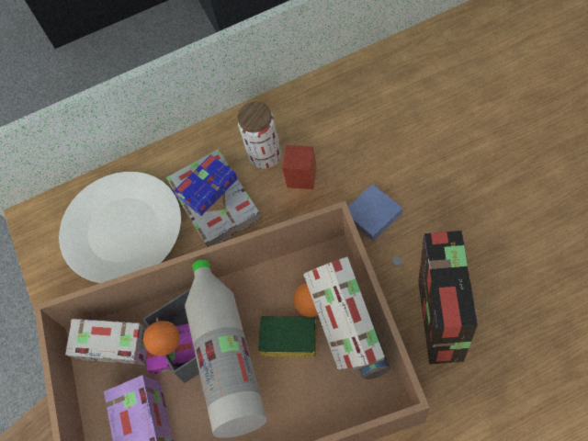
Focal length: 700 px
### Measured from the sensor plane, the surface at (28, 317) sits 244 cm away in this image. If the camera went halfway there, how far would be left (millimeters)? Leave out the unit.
1220

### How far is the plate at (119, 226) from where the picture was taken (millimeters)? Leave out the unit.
1627

